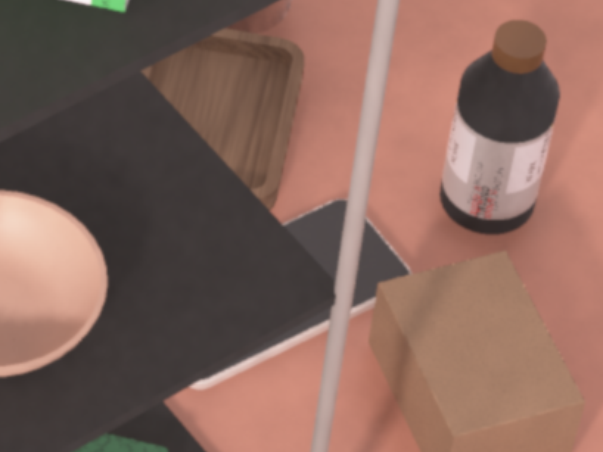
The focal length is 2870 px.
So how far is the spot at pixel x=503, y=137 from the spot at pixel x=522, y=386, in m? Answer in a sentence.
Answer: My estimate is 0.16 m.
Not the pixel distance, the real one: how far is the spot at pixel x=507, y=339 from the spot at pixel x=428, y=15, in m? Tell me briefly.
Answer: approx 0.31 m
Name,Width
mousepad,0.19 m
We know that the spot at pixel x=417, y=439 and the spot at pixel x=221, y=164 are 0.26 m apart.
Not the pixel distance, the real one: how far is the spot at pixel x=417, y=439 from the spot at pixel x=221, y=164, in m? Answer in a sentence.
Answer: The stated value is 0.26 m.
